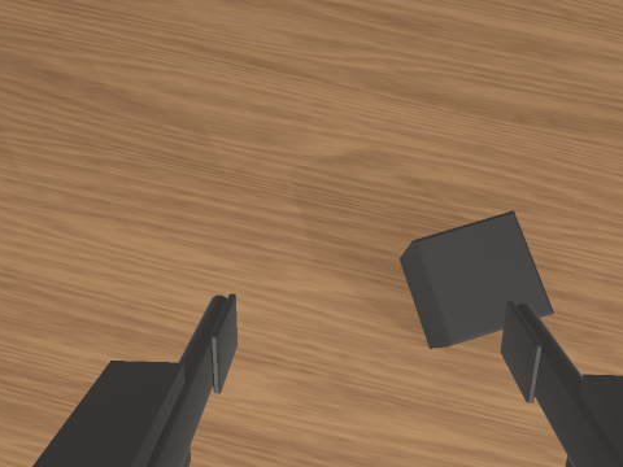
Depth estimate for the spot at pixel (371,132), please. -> 26.1 cm
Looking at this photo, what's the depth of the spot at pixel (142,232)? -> 25.3 cm
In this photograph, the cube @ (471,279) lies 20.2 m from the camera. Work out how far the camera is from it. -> Roughly 20.2 cm. The 20.2 m figure must have the wrong number or unit.
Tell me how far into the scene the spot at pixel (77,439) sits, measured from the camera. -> 9.4 cm
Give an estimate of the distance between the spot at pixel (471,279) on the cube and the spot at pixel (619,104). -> 13.3 cm
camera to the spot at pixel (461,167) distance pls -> 25.5 cm
